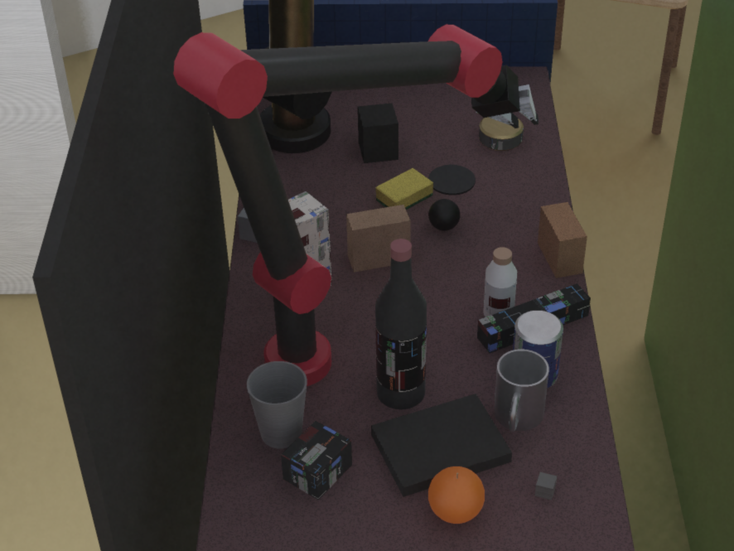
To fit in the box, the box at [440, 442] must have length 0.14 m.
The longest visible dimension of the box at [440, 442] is 0.18 m.
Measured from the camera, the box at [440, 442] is 1.96 m away.
